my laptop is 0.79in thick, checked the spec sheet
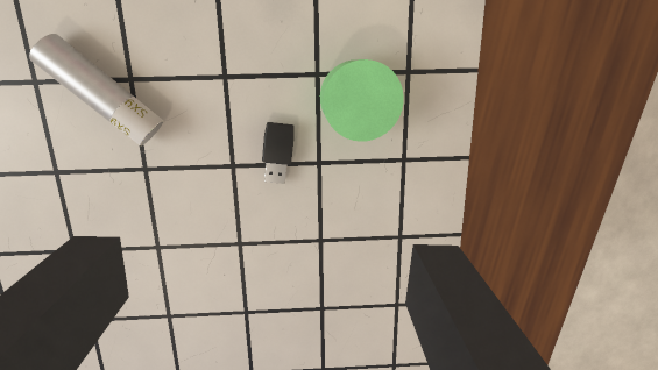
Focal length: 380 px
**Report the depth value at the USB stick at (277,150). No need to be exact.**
~8in

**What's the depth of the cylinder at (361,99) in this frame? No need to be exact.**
~7in

